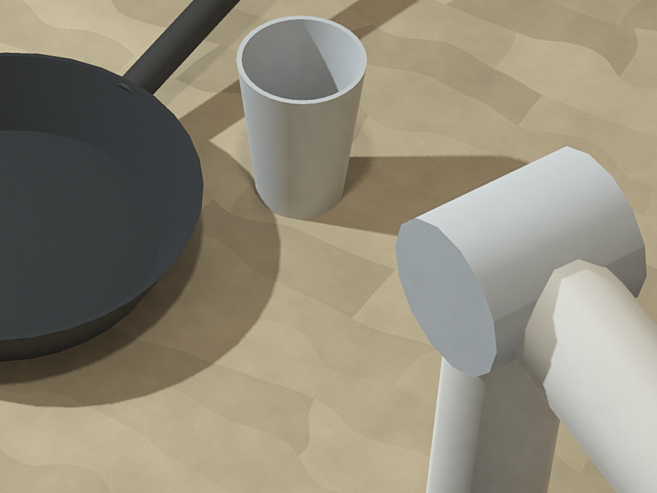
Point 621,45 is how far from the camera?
1.81 m, roughly.
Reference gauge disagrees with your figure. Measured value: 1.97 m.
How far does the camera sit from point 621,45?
The depth is 1.97 m.
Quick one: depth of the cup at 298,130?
1.77 m.
